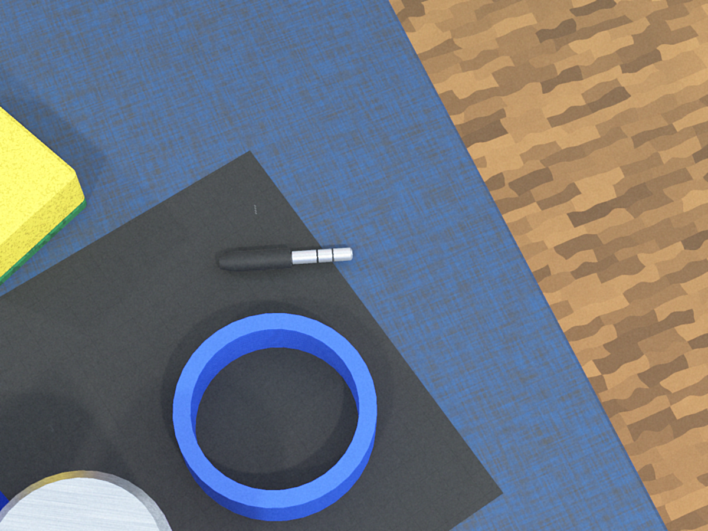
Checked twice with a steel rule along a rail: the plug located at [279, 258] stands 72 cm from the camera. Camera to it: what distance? 72 cm
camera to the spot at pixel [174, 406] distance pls 67.1 cm
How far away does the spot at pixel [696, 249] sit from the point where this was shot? 156.5 cm
